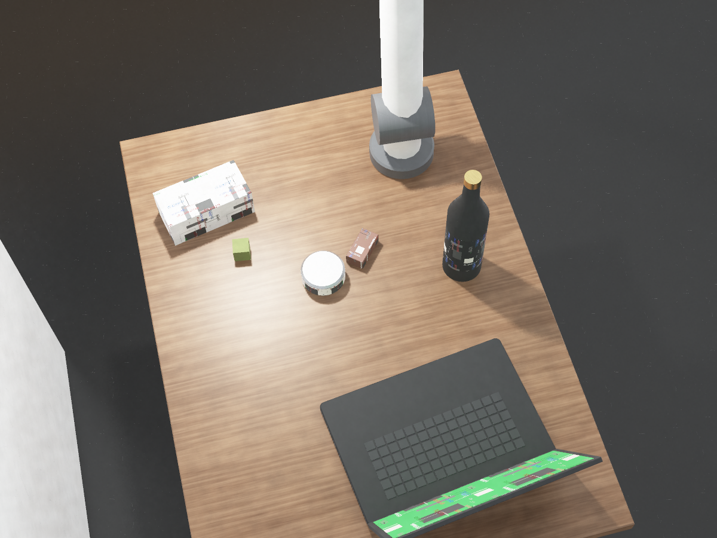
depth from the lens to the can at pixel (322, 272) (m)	2.11
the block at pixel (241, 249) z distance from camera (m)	2.14
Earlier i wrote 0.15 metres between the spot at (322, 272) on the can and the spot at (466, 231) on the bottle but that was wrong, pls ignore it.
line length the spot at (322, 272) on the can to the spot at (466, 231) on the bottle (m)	0.3
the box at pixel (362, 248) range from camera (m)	2.15
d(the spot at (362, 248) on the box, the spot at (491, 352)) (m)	0.32
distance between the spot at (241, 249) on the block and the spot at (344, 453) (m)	0.46
